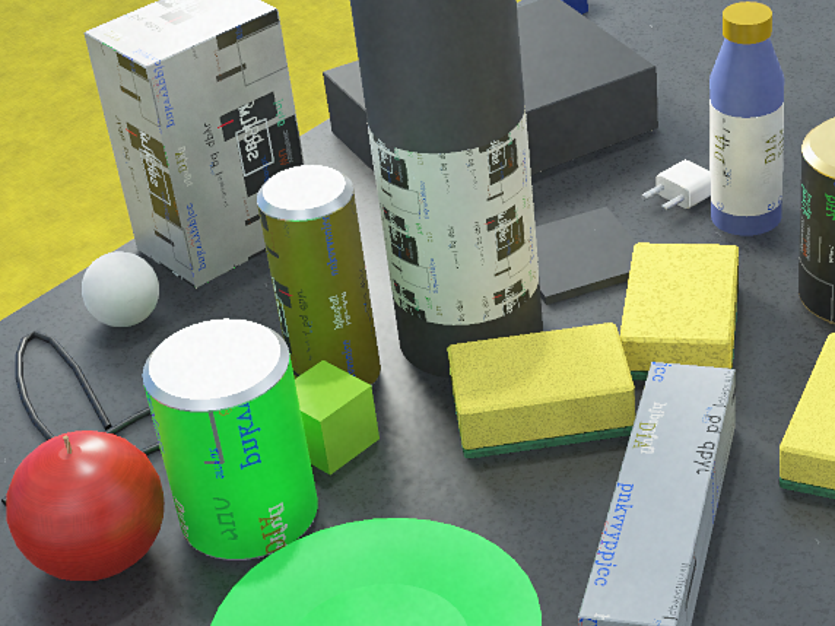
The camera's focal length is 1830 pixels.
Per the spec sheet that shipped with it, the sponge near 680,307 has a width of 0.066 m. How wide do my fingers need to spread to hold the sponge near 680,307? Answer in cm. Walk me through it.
True size ≈ 6.6 cm, as given
There's nothing to calculate: the width is 6.6 cm.
